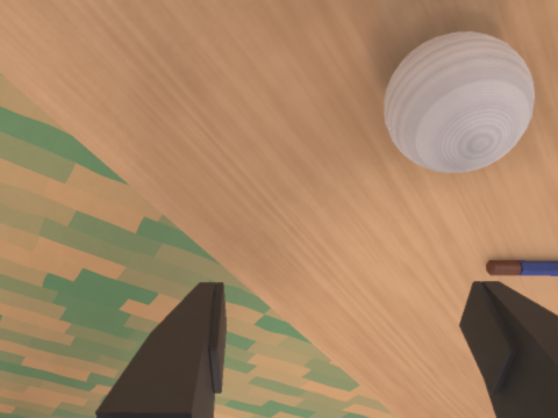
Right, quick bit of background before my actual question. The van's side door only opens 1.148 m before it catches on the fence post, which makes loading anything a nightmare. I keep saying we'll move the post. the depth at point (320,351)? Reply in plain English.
0.271 m from the camera.
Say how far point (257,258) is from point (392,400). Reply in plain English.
Somewhere around 0.171 m.
